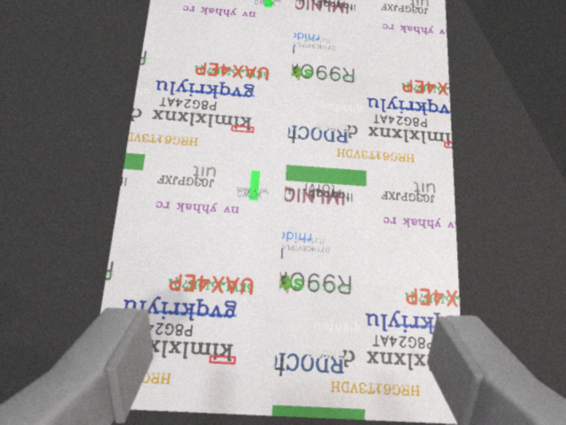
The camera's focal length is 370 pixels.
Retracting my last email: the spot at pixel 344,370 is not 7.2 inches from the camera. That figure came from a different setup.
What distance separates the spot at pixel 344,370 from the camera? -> In camera coordinates, the spot at pixel 344,370 has a depth of 8.4 inches.
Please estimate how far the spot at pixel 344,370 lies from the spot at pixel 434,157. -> The spot at pixel 344,370 and the spot at pixel 434,157 are 5.7 inches apart.
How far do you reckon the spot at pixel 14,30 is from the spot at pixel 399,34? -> The vector from the spot at pixel 14,30 to the spot at pixel 399,34 has a length of 10.3 inches.
